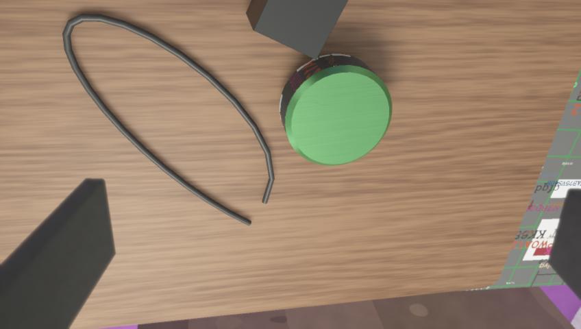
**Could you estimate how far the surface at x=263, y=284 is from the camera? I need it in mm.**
477 mm.

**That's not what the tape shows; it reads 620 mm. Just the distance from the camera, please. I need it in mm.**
620 mm.

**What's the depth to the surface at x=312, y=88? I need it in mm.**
438 mm.

